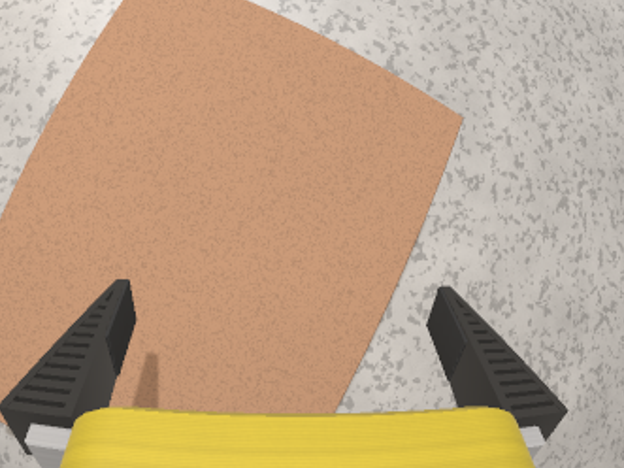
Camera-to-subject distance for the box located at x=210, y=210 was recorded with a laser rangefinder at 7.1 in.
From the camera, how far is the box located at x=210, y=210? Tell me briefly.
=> 7.1 in from the camera.
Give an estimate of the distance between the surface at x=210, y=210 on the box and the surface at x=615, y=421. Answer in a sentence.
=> It comes to 15.2 in.
